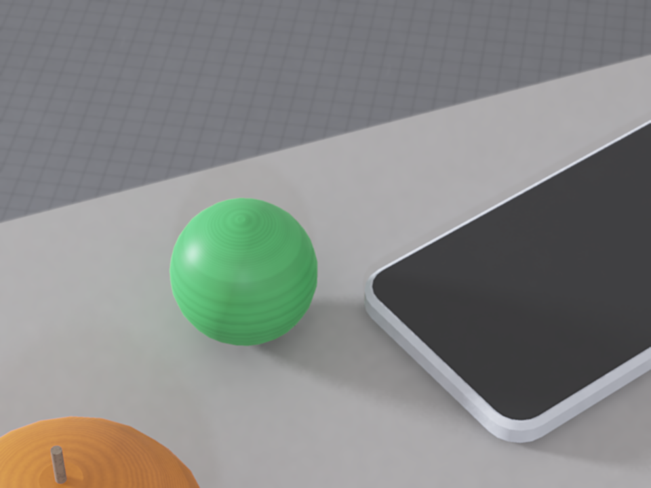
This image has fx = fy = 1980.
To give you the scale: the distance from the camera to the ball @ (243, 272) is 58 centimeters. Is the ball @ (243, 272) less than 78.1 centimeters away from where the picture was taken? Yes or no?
yes
